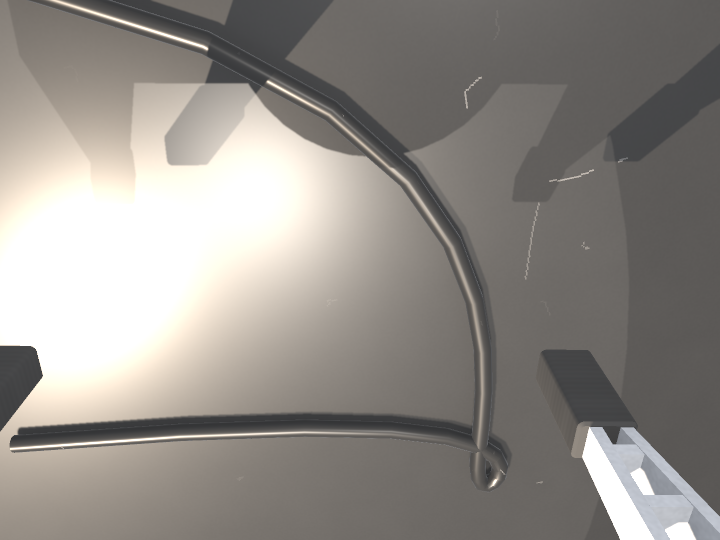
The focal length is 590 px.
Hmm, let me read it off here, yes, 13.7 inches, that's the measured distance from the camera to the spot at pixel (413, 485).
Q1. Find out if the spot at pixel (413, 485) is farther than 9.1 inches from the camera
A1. Yes

